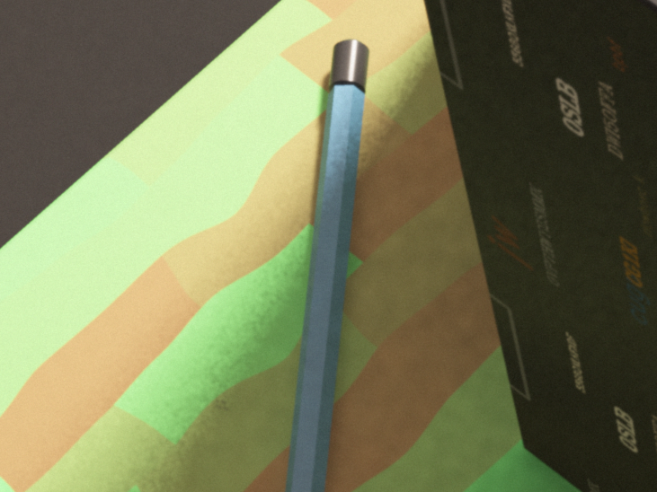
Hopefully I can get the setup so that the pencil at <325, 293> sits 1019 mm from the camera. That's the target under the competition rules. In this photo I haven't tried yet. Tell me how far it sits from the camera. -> 737 mm
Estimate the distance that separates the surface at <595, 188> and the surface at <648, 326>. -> 37 mm
